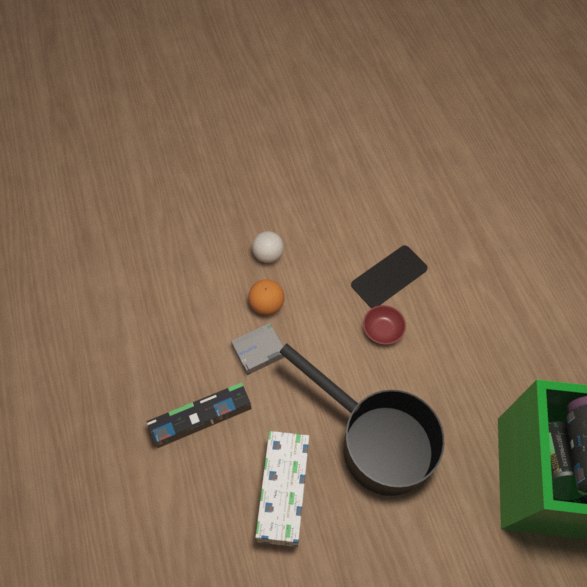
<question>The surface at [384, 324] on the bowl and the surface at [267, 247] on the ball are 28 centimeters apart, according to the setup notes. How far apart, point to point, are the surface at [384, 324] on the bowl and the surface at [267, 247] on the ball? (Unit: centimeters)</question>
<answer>28 centimeters</answer>
